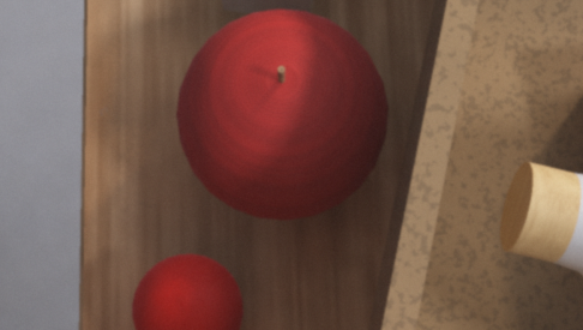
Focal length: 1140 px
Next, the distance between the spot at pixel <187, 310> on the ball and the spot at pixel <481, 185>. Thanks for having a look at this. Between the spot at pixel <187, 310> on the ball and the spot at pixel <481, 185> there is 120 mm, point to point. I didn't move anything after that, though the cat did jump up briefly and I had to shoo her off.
120 mm.
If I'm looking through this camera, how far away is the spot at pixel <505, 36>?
Around 431 mm.
